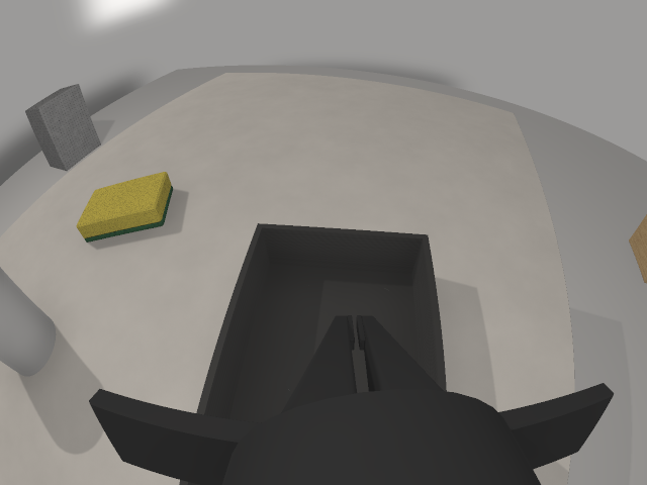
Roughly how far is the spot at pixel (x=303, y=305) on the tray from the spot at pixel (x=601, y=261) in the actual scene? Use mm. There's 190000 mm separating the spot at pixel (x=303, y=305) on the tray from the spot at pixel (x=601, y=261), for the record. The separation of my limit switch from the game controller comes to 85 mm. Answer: It looks closer to 2178 mm, so I'd double-check that 190000 mm.
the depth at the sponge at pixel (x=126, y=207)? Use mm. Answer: 281 mm
